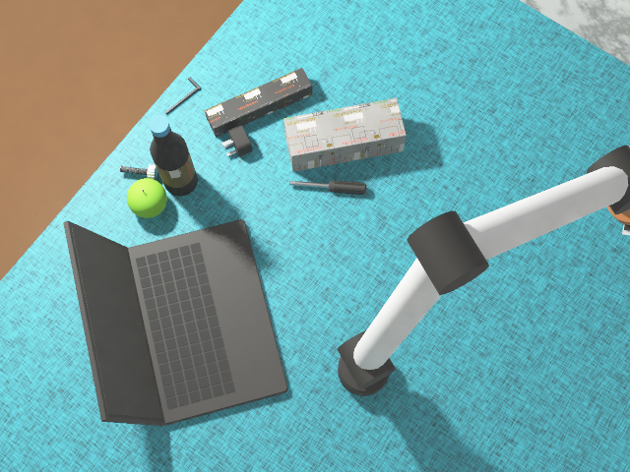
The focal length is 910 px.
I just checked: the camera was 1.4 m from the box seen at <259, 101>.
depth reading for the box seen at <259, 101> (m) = 1.4
